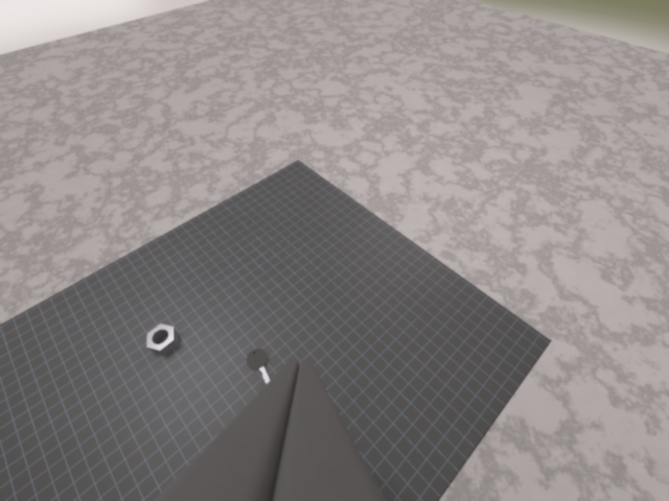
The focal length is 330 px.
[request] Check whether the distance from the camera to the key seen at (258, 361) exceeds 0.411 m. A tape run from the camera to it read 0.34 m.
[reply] nope
